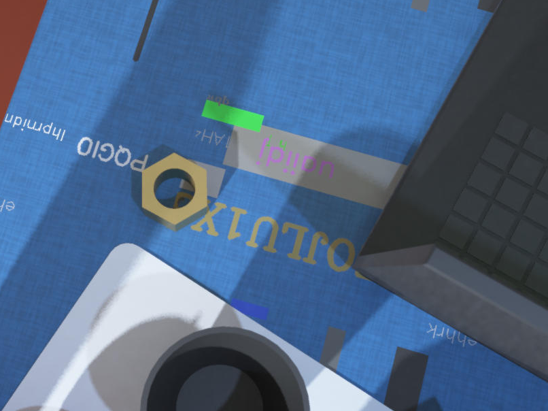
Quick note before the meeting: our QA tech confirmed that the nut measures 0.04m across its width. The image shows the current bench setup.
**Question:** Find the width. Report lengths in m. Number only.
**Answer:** 0.04

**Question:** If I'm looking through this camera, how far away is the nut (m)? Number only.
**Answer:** 0.48

